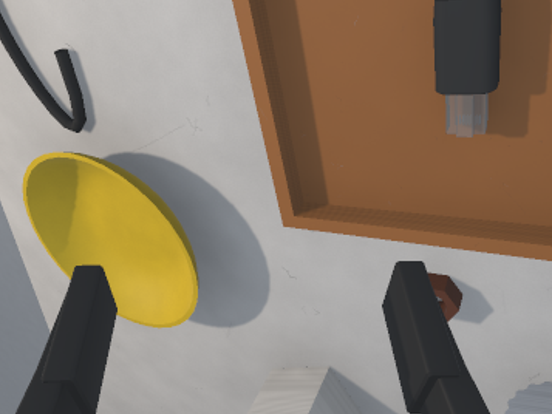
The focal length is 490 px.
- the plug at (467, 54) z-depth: 14.8 cm.
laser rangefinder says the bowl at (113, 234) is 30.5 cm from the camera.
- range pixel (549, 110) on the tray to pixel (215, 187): 14.7 cm.
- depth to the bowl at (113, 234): 30.5 cm.
